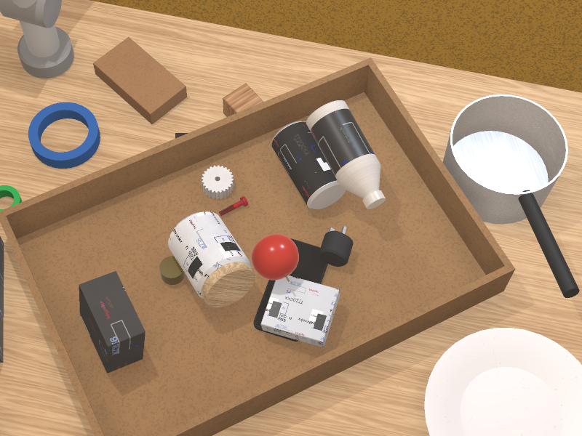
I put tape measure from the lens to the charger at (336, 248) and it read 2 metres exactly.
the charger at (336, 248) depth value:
2 metres
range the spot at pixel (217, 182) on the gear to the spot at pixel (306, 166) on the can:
0.2 metres
